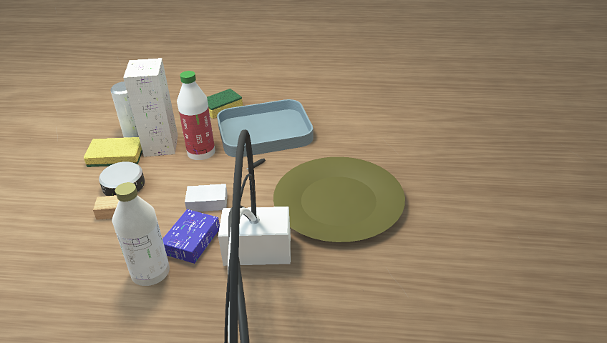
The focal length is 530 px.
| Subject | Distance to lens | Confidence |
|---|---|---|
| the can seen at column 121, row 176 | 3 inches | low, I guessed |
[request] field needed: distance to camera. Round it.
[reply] roughly 41 inches
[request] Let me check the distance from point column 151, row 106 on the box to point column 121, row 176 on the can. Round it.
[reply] roughly 6 inches
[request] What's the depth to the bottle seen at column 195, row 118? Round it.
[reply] roughly 43 inches
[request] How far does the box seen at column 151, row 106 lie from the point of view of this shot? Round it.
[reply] roughly 43 inches
